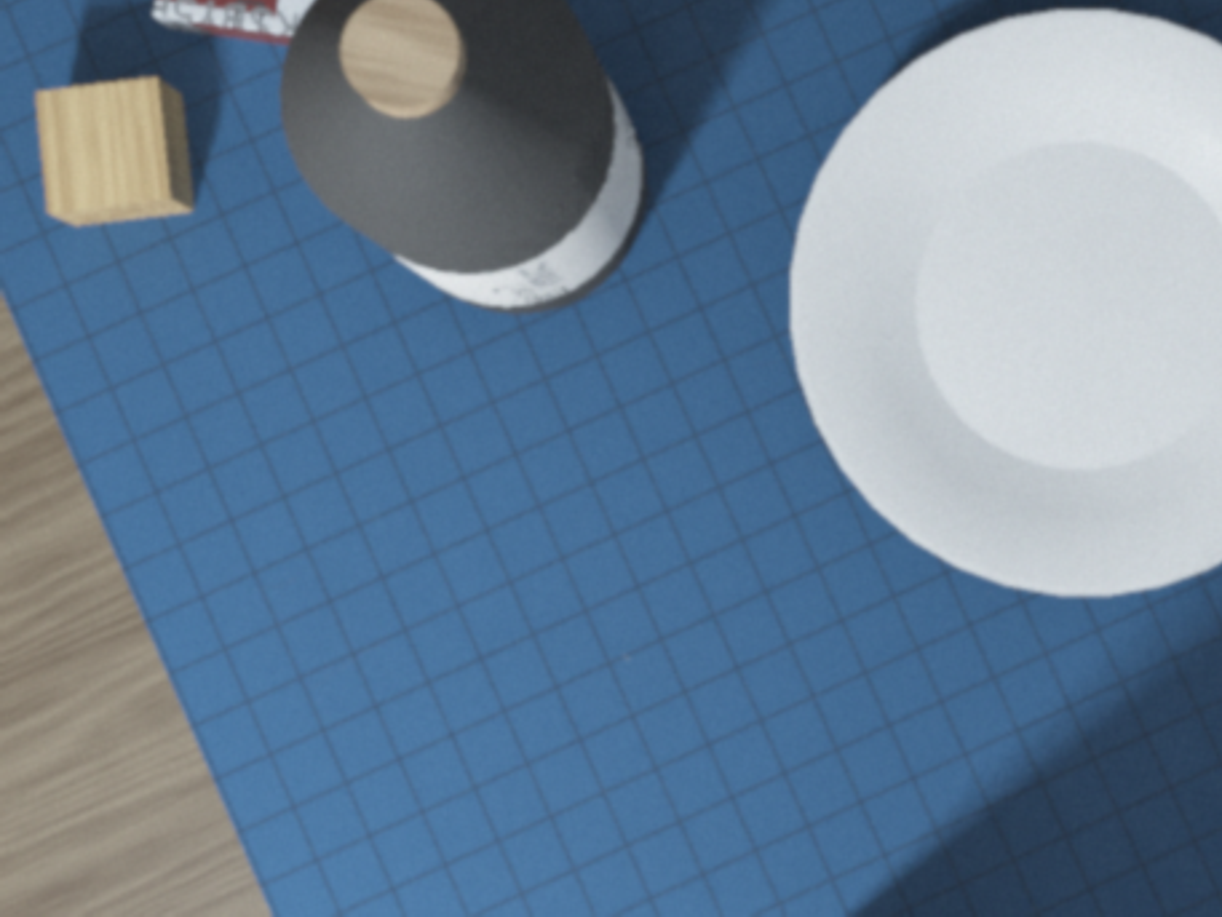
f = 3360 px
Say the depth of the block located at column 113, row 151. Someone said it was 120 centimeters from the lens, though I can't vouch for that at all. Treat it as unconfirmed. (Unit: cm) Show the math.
Actual span ≈ 4.8 cm
Edge pixels: (44, 159), (185, 144)
Span in the image = √((185 − 44)² + (159 − 144)²) = 142 px
Depth = focal length × actual span ÷ span in the image = 3360 × 4.8 ÷ 142 = 113.6 cm
